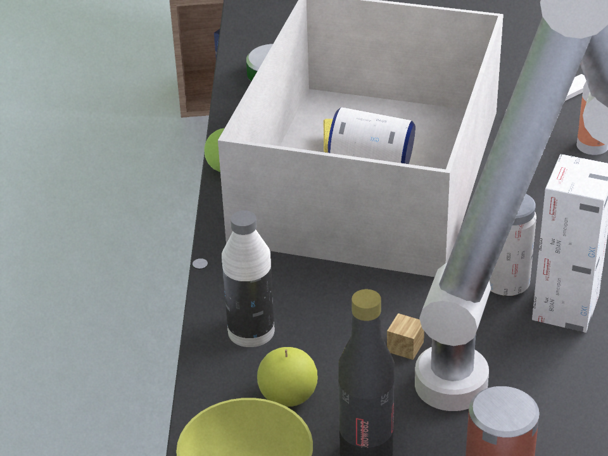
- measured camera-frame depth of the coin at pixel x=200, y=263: 1.83 m.
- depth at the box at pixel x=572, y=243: 1.63 m.
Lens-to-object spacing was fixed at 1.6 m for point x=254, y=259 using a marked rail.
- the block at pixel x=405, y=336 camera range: 1.63 m.
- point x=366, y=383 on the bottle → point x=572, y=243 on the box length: 0.34 m.
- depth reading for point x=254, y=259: 1.6 m.
